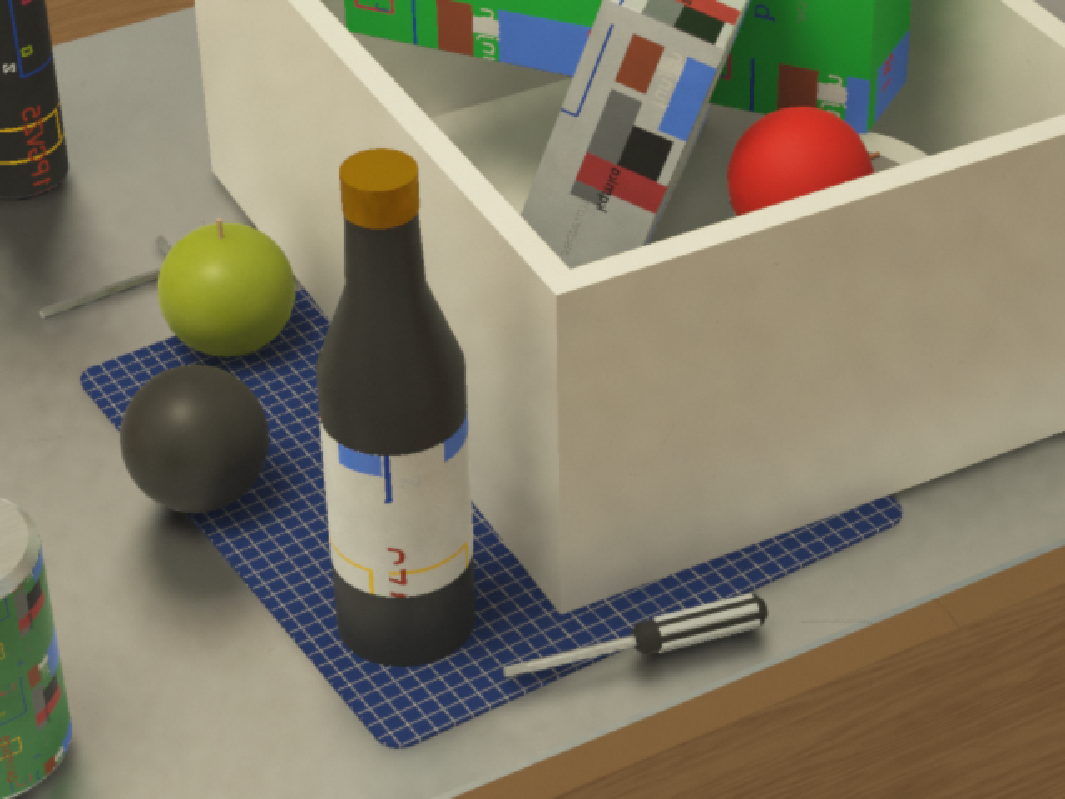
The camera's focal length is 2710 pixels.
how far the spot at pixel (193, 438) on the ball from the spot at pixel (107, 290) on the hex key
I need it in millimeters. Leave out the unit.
204

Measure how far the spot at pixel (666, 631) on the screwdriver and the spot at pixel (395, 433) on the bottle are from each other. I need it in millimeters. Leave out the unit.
157

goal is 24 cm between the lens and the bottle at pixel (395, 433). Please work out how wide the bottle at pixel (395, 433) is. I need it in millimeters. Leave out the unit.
59

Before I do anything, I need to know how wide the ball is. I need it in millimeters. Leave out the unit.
65

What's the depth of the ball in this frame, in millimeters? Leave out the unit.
1187

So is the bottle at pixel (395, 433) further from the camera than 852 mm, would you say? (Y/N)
Y

